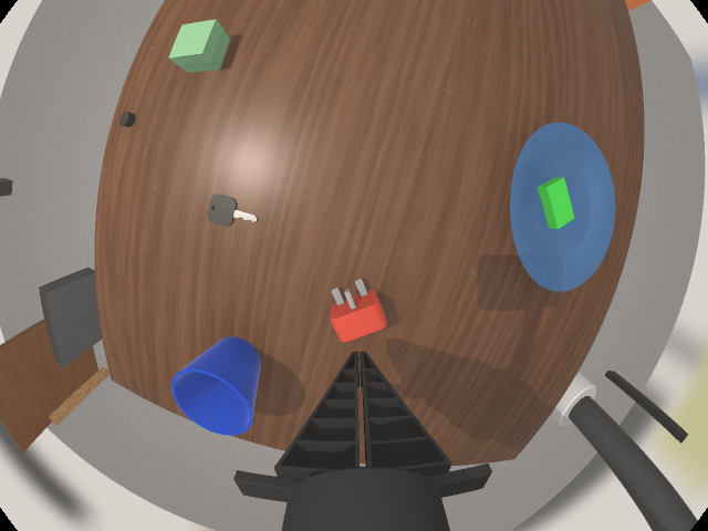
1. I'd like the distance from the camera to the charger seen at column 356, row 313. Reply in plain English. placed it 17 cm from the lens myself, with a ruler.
Depth: 17 cm.
